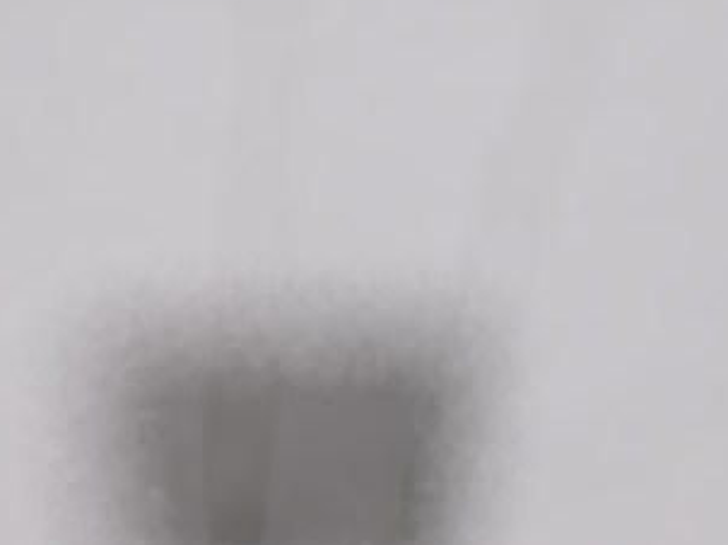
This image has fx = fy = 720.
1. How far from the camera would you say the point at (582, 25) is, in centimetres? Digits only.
8.6
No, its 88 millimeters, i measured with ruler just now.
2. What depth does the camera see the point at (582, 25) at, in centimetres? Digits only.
8.8
